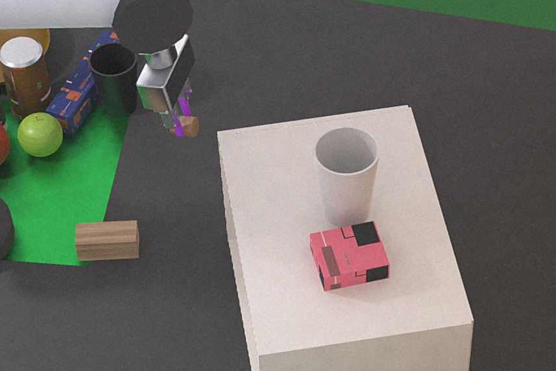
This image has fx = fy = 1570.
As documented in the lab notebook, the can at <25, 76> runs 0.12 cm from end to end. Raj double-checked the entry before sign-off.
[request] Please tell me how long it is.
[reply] 0.12 cm can't be right. It looks like about 0.12 m.
